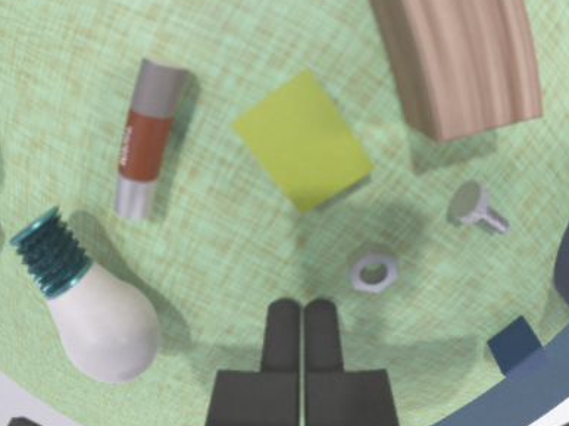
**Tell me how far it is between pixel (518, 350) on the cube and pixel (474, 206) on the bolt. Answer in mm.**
I get 97 millimetres.

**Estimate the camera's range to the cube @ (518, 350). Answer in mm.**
Somewhere near 108 millimetres.

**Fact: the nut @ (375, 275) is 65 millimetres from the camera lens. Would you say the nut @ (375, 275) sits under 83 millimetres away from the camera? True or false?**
true

